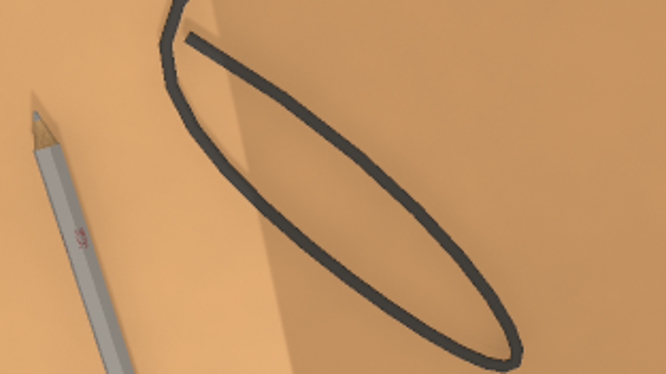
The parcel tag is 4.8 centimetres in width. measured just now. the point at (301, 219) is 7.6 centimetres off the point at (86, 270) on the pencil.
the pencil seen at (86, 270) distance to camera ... 37.3 centimetres
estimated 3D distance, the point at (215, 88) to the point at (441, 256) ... 9.7 centimetres
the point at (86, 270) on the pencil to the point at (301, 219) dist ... 7.6 centimetres
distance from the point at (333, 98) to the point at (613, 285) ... 11.6 centimetres
